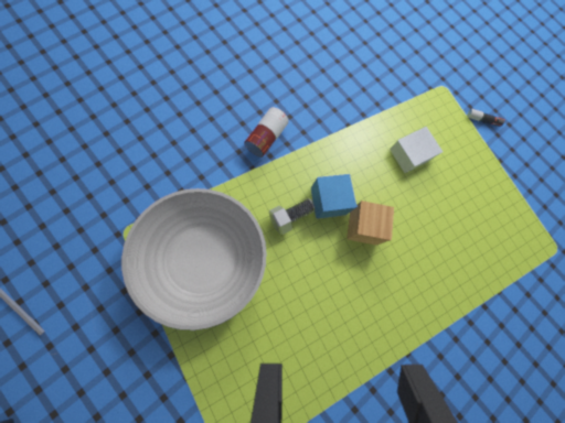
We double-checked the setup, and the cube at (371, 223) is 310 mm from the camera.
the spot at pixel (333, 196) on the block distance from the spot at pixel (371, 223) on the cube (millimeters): 45
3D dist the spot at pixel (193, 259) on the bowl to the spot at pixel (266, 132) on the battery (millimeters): 151
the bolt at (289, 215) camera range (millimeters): 319
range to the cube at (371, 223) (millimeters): 310
